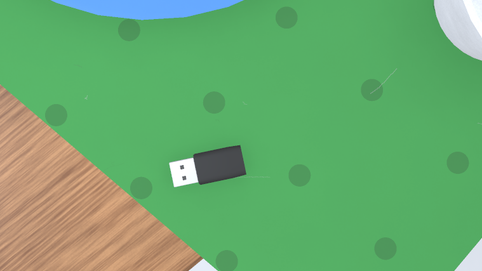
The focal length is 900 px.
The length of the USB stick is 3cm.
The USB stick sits 37cm from the camera.
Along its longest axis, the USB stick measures 3cm.
